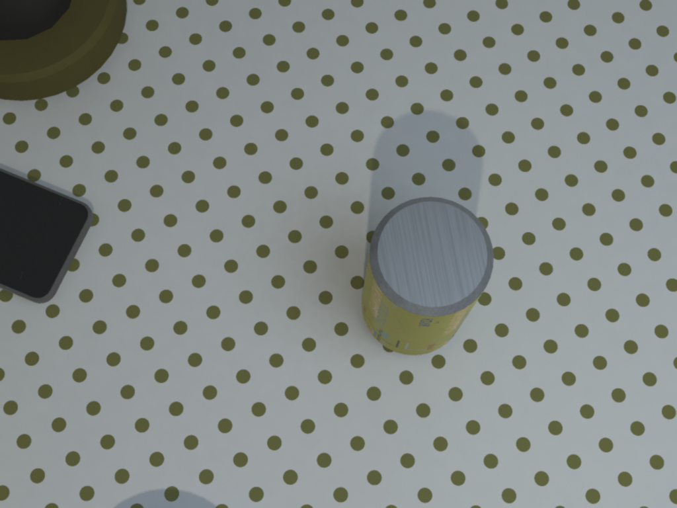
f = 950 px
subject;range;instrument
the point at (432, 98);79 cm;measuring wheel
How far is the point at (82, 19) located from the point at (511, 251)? 39 cm
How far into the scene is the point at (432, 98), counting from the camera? I'll go with the given 79 cm.
